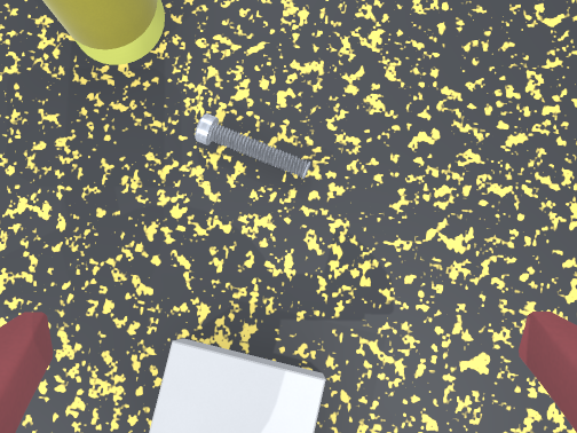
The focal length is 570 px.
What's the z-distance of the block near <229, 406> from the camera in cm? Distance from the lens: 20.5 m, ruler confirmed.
Roughly 20.5 cm. The 20.5 m figure must have the wrong number or unit.
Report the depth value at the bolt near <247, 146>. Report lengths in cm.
About 23.6 cm
